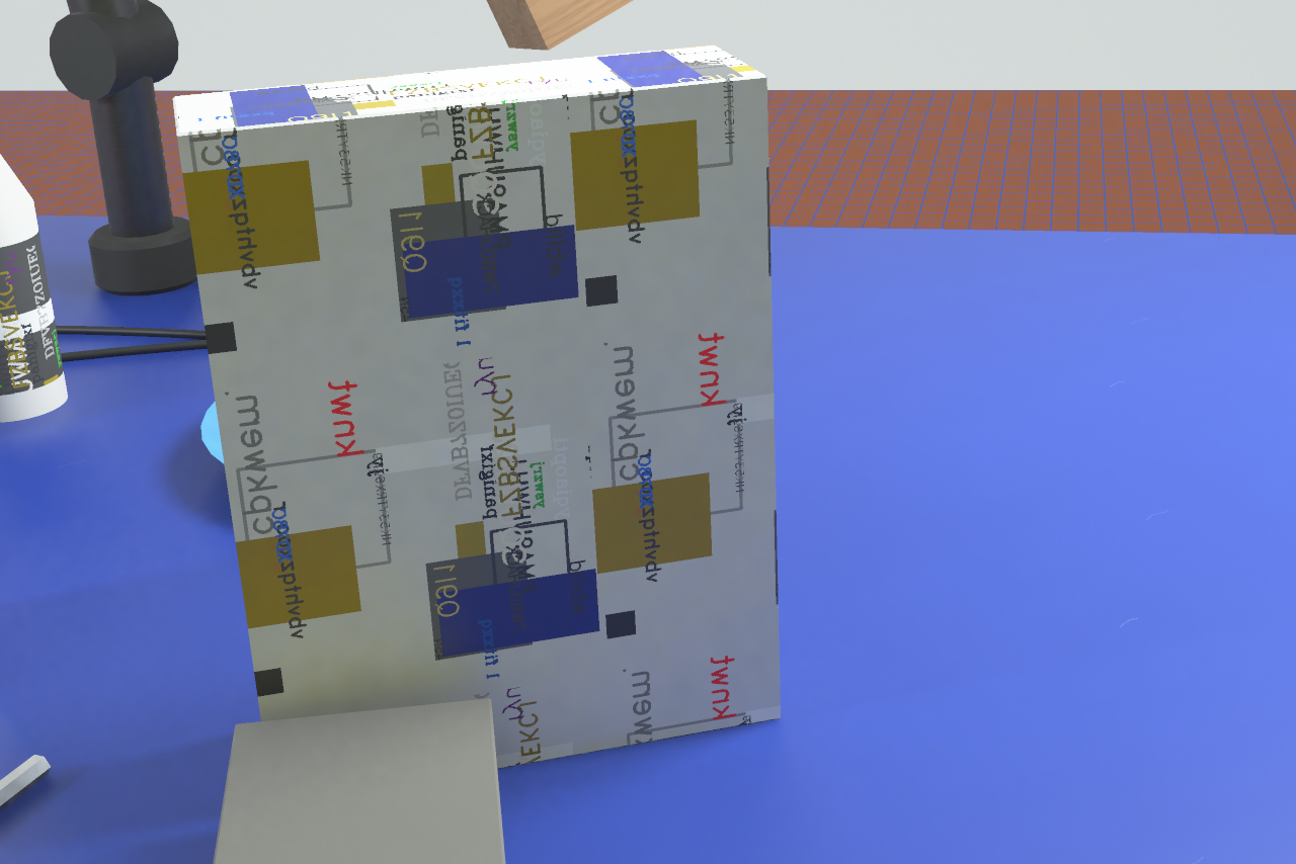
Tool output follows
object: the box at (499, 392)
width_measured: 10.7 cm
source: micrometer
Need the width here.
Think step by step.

Real span = 10.7 cm (given)
So the width is 10.7 cm.
